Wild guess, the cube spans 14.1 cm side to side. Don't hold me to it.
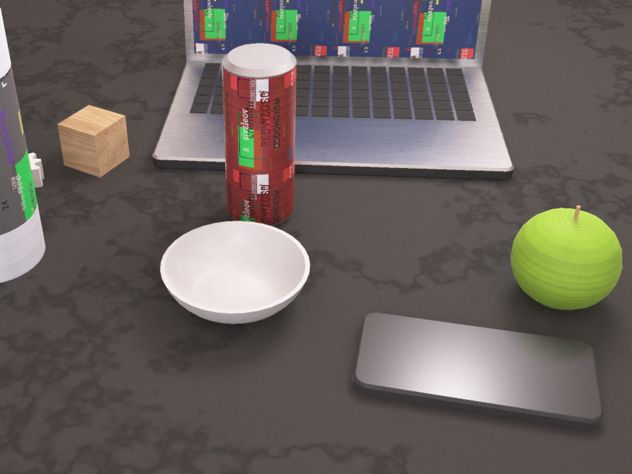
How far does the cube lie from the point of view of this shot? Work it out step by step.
Real size: about 5.7 cm
Edge pixels: (61, 146), (127, 135)
Apparent size = sqrt((127 - 61)^2 + (146 - 135)^2) = 67 px
Focal length: about 830 px
Distance from the camera = focal length * real size / apparent size = 830 * 5.7 / 67 = 70.6 cm
